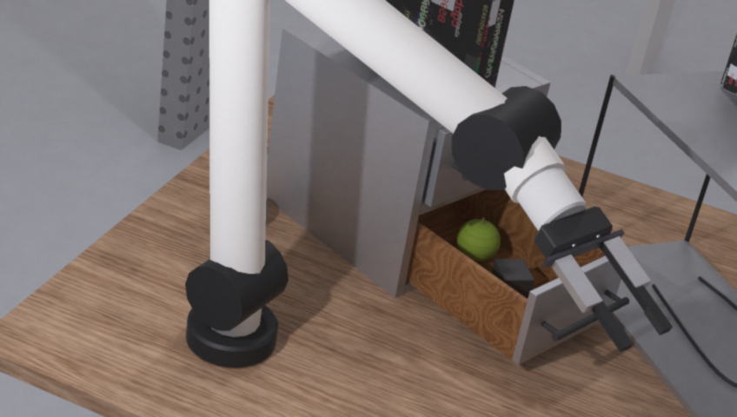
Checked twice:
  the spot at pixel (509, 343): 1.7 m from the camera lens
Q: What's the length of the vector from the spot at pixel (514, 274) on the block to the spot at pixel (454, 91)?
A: 0.5 m.
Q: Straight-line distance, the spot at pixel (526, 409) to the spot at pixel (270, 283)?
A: 0.4 m.
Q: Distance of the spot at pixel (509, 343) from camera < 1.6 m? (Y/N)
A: N.
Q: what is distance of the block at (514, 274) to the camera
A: 1.8 m.
